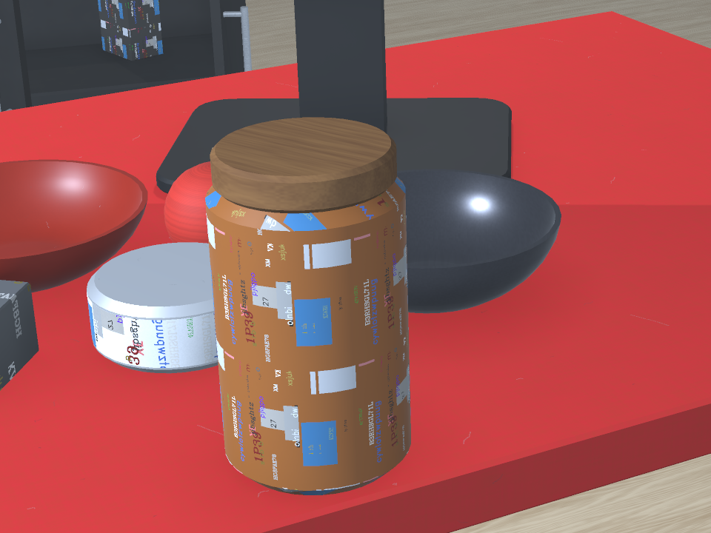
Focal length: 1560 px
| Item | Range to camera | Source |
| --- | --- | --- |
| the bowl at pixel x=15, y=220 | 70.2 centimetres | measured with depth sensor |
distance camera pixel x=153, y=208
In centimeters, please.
73.1 centimetres.
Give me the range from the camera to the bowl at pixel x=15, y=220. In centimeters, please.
70.2 centimetres.
